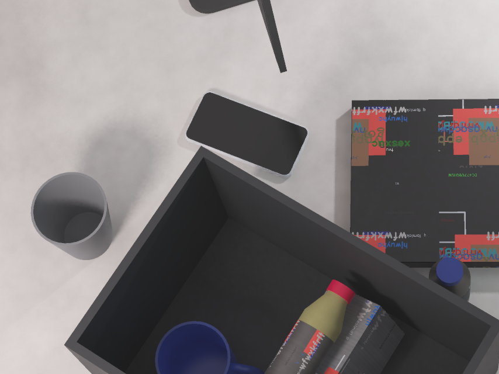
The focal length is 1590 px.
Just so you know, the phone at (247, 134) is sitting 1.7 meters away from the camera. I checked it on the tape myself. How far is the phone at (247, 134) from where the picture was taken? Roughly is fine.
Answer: 1.7 meters
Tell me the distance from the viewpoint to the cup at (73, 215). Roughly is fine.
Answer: 1.7 meters
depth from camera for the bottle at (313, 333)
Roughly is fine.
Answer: 1.5 meters
